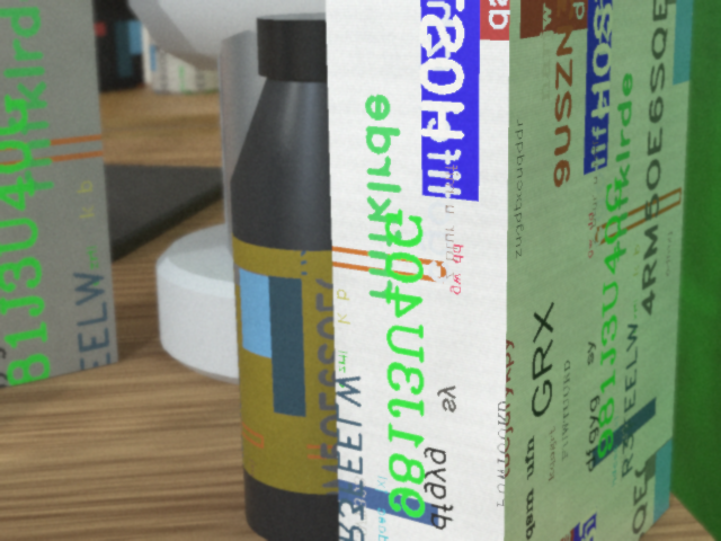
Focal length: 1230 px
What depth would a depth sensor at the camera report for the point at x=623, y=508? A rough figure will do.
0.28 meters
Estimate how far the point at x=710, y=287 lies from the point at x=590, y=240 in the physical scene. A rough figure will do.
0.6 meters
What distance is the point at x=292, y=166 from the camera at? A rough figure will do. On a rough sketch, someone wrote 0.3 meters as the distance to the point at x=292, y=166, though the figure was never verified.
0.27 meters
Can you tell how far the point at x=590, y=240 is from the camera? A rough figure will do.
0.25 meters
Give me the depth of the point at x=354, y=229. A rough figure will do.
0.23 meters
